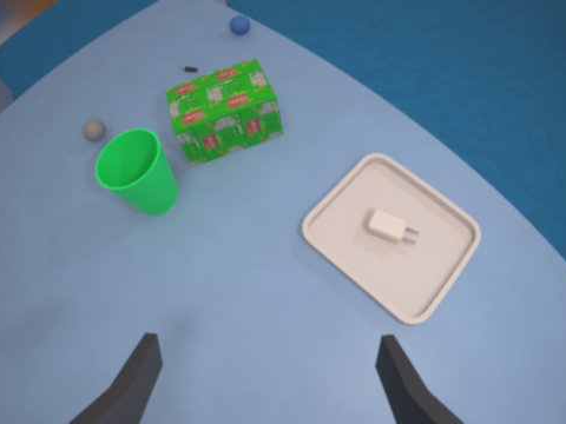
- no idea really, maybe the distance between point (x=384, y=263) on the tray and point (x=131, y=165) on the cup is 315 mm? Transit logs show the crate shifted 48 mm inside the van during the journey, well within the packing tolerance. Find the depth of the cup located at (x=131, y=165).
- about 415 mm
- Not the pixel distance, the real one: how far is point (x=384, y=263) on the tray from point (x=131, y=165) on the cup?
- about 339 mm
